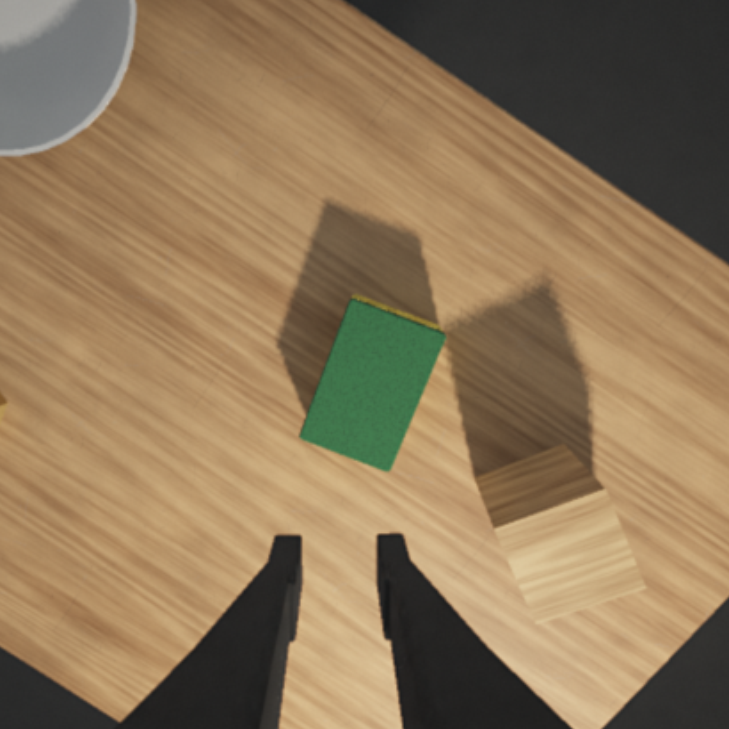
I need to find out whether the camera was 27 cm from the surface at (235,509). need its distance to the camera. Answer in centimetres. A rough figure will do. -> The camera is 36 cm from the surface at (235,509).
